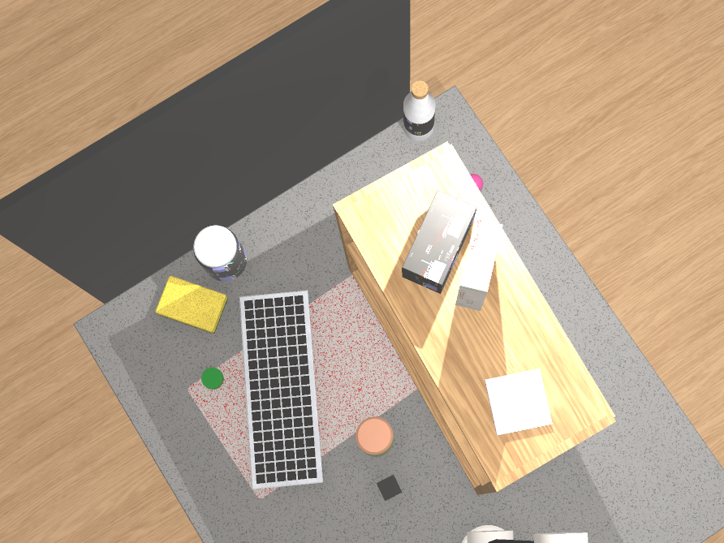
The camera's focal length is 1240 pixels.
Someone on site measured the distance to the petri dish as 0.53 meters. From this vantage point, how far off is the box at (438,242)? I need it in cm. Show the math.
Physical size ≈ 13.7 cm
Edges: (419, 284), (457, 198)
Apparent size = √((457 - 419)² + (284 - 198)²) = 94 px
Depth = focal length · physical size / apparent size = 1240 · 13.7 / 94 = 180.7 cm
